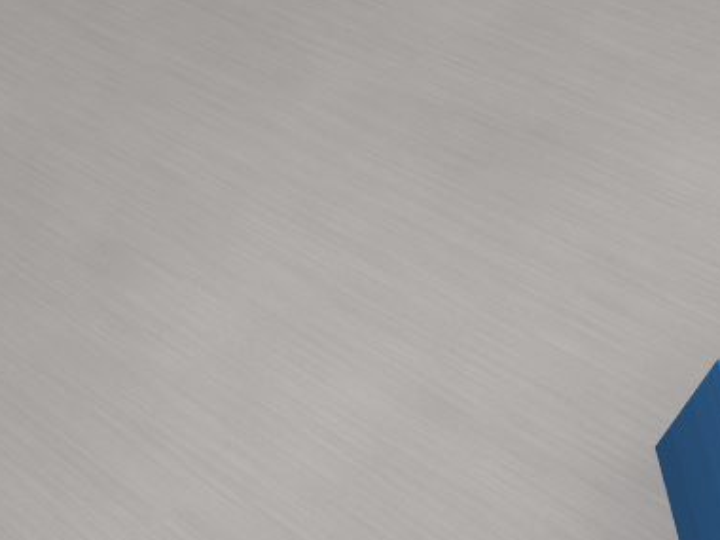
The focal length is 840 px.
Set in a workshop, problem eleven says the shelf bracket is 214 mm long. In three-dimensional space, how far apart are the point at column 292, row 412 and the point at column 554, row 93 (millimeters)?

87

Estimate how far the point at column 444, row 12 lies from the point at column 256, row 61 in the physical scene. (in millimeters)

44

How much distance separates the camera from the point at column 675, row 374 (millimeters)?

150

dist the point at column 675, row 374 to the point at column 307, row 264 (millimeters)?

71

